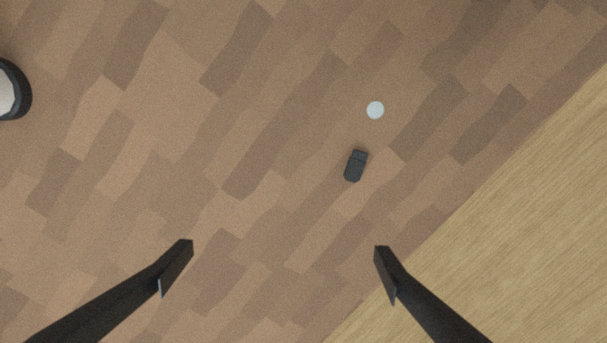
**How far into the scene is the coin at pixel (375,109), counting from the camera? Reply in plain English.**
The range from the camera to the coin at pixel (375,109) is 399 millimetres.

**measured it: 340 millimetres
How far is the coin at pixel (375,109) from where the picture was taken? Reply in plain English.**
In camera coordinates, the coin at pixel (375,109) has a depth of 340 millimetres.

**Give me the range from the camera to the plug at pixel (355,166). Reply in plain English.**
The depth of the plug at pixel (355,166) is 349 millimetres.

